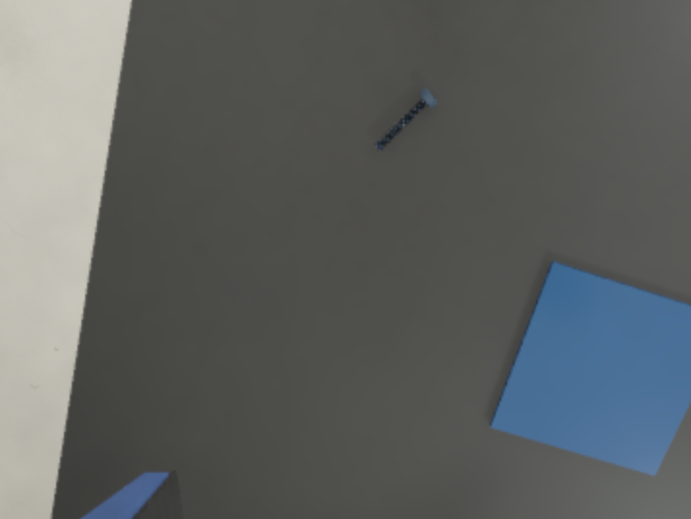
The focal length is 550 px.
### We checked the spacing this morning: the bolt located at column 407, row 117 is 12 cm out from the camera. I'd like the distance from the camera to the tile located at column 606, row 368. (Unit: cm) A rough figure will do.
12

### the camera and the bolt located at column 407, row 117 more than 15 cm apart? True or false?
false

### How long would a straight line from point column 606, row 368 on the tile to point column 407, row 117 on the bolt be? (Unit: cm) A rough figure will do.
8

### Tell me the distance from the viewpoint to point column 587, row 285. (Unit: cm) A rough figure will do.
12

